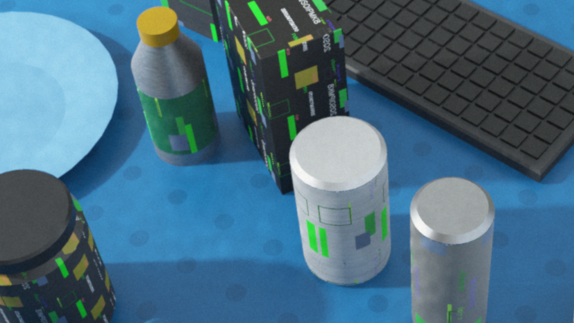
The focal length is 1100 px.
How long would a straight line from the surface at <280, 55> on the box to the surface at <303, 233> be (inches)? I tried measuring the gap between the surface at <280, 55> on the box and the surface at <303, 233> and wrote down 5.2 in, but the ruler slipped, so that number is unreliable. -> I get 5.1 in.
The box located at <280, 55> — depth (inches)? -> It's 29.9 in away.
